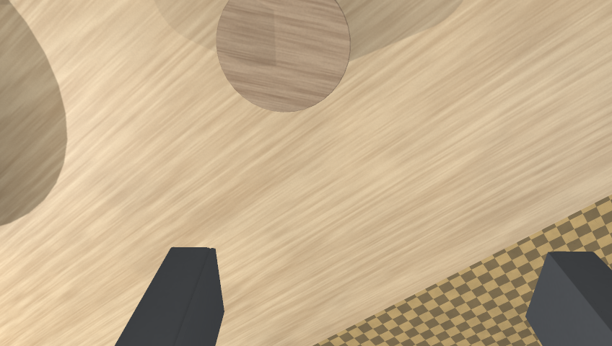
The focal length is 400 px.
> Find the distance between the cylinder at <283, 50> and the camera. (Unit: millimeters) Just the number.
149
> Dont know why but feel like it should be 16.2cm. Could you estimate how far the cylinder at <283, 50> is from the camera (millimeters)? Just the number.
149
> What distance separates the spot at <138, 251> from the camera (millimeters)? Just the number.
252
